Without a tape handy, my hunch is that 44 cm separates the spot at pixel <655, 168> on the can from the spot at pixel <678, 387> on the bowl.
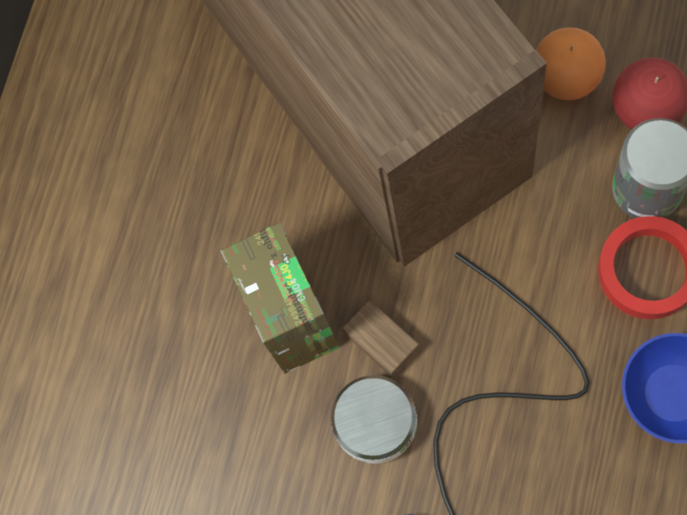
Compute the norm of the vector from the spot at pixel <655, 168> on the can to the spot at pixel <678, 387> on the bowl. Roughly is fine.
around 22 cm
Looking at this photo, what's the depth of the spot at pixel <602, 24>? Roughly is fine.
around 148 cm
